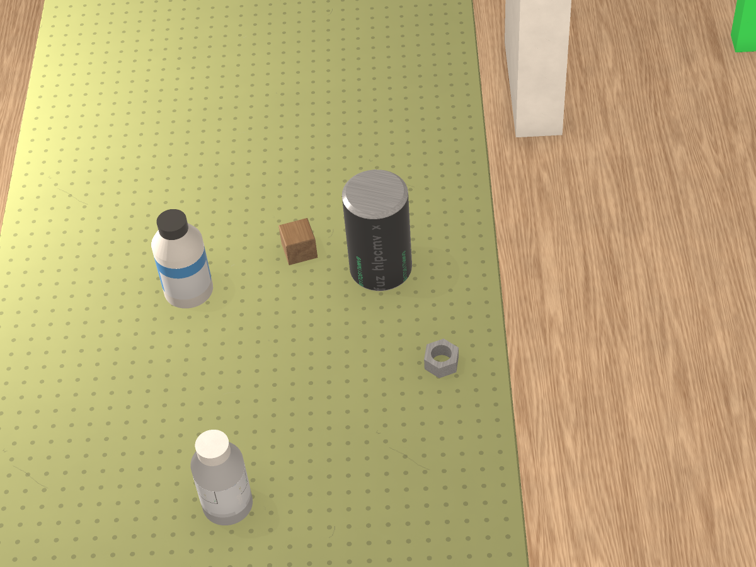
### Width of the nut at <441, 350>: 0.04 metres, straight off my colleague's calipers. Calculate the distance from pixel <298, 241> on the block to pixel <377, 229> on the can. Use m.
I get 0.14 metres.

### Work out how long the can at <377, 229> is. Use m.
It's 0.16 metres long.

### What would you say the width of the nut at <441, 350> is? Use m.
It's 0.04 metres, as stated.

